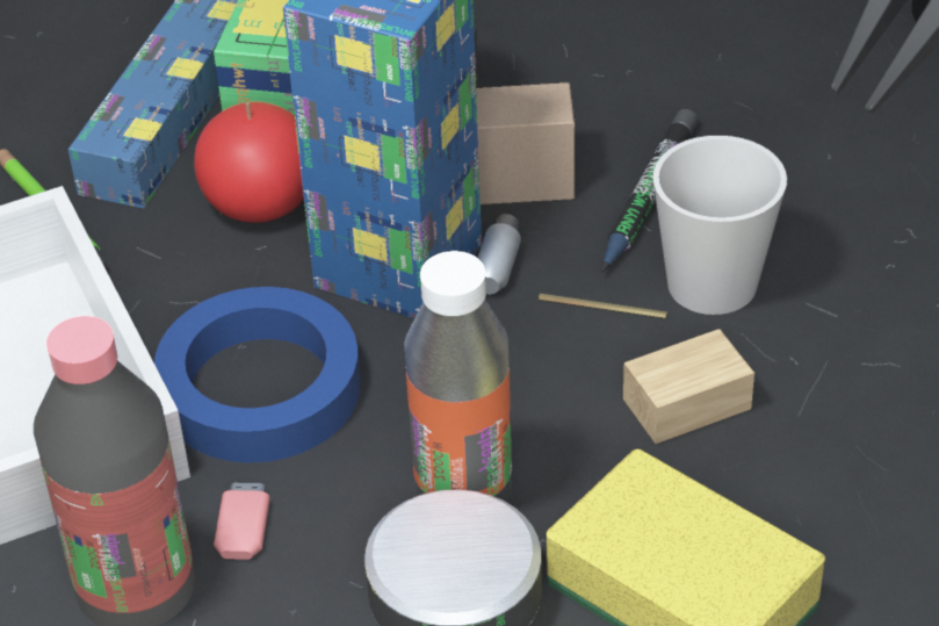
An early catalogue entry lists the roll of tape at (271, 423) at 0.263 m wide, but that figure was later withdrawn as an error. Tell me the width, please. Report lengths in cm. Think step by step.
Depth ≈ 114.9 cm
Opposite edges: (175, 406), (354, 338)
Span in pixels = √((354 - 175)² + (406 - 338)²) = 191 px
Focal length ≈ 2170 px
True span = depth × span in pixels / focal length = 114.9 × 191 / 2170 = 10.1 cm
